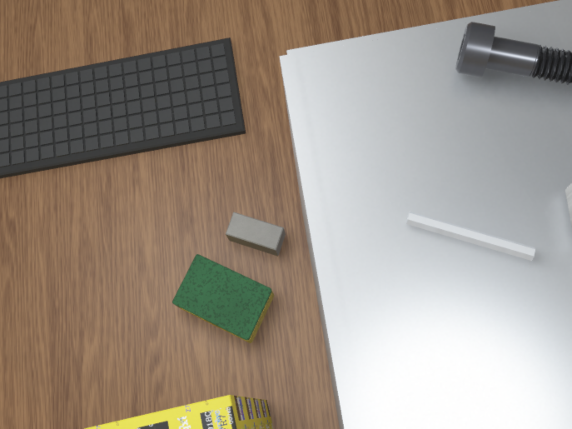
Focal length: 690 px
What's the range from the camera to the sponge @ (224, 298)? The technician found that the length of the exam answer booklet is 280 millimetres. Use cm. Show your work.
Actual size ≈ 9.7 cm
Edges: (184, 278), (263, 317)
Size in pixels = √((263 − 184)² + (317 − 278)²) = 88 px
Distance = focal length × actual size / size in pixels = 690 × 9.7 / 88 = 76.1 cm
